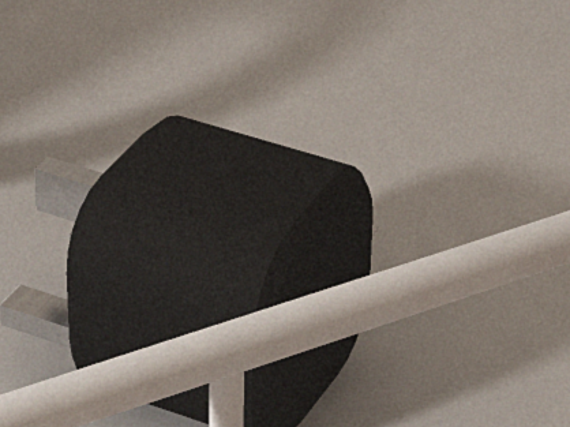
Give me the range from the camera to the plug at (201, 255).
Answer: Approximately 37.9 centimeters.
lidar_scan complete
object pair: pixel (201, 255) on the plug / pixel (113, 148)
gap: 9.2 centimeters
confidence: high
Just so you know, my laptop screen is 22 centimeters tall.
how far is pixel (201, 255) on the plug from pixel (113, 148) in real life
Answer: 9.2 centimeters.
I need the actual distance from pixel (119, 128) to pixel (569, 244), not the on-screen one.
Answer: Approximately 22 centimeters.
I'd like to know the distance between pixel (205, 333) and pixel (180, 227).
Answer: Approximately 13.6 centimeters.
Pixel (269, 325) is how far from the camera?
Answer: Approximately 24.8 centimeters.
